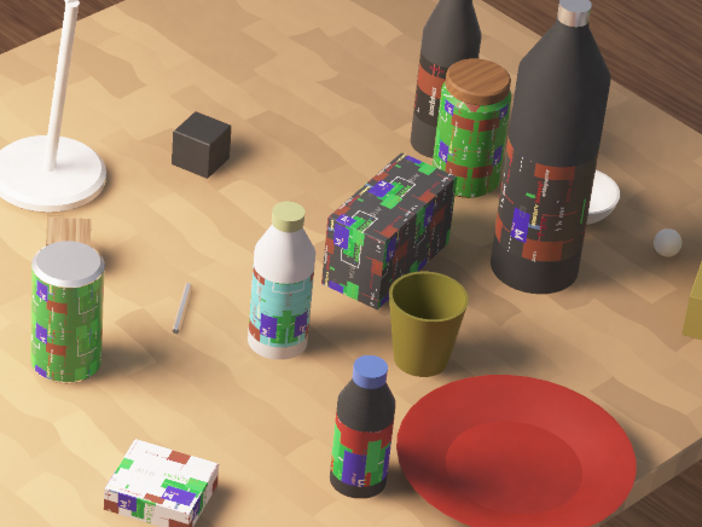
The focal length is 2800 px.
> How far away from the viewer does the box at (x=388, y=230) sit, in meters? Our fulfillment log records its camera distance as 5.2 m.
5.2
